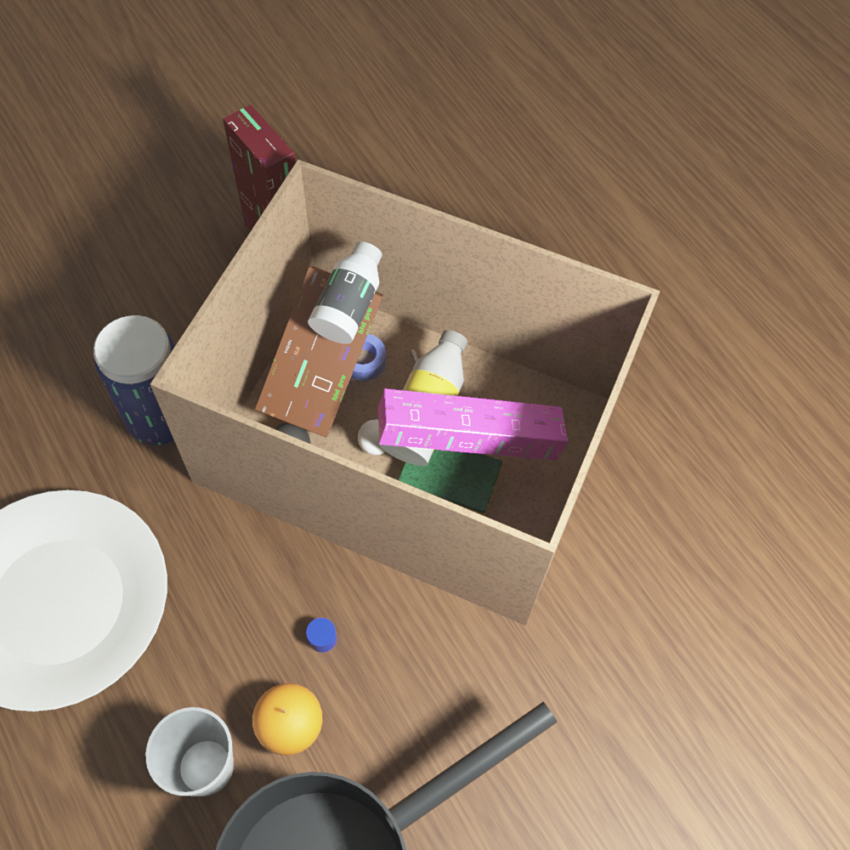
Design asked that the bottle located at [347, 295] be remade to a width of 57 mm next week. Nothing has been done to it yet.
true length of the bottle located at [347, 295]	109 mm
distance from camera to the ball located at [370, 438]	1127 mm
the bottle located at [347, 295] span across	49 mm
